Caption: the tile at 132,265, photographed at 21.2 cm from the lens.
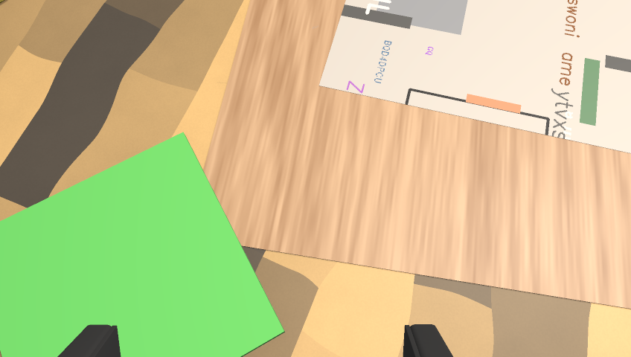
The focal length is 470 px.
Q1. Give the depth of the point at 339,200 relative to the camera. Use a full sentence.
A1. In camera coordinates, the point at 339,200 has a depth of 22.4 cm.

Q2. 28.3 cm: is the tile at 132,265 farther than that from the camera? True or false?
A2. False

